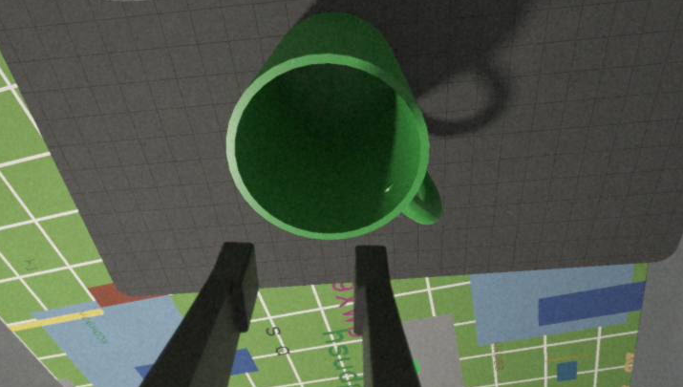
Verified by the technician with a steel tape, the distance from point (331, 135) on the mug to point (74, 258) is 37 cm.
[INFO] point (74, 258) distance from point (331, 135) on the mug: 37 cm
